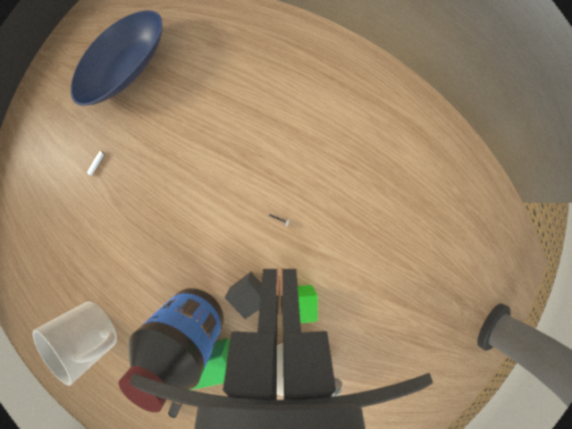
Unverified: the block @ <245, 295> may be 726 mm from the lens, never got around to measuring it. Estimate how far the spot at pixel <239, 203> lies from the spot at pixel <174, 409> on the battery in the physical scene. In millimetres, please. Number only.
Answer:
301
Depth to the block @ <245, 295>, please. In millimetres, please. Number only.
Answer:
163
